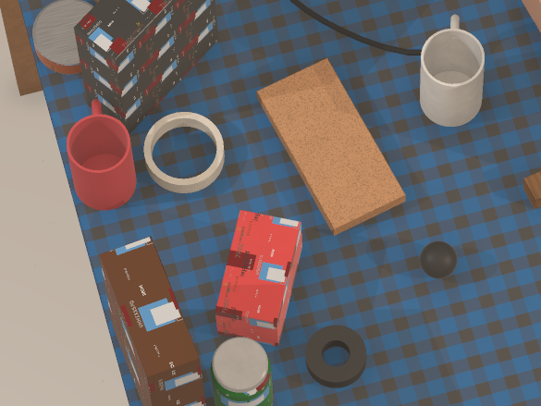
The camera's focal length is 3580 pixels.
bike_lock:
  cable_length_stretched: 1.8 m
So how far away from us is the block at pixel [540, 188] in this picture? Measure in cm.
408 cm, roughly.
